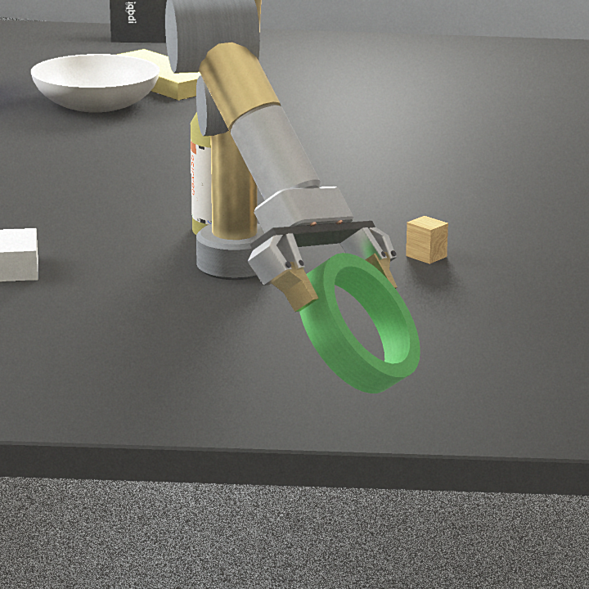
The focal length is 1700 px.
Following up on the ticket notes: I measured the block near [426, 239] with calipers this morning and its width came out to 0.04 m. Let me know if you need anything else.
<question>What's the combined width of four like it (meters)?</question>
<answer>0.16 m.</answer>
